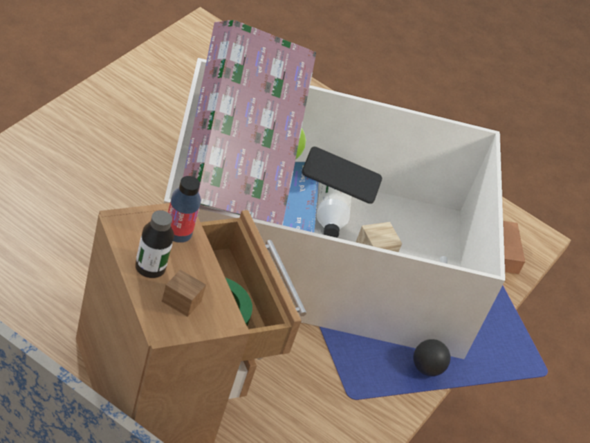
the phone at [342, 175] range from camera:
2.42 m
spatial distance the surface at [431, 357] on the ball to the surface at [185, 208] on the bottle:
0.59 m
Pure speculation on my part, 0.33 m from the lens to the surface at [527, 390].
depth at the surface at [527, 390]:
3.26 m
